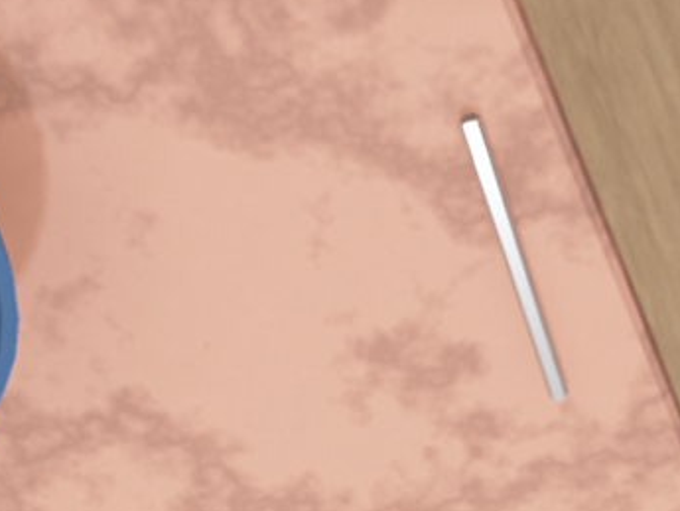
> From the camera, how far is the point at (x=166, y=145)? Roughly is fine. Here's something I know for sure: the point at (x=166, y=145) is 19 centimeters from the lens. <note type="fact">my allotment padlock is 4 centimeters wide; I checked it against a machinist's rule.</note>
19 centimeters.
